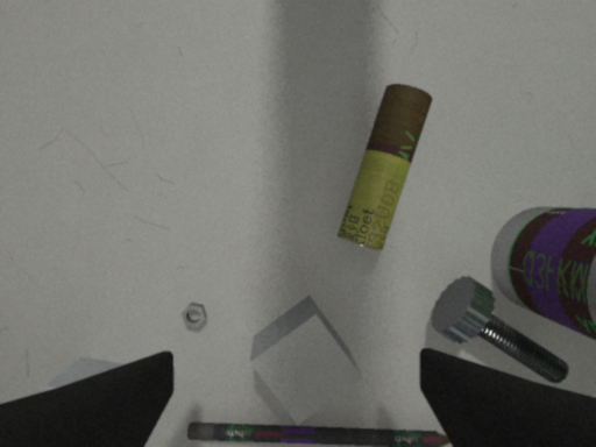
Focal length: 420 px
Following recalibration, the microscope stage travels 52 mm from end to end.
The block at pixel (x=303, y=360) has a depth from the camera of 168 mm.
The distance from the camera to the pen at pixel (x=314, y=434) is 197 mm.
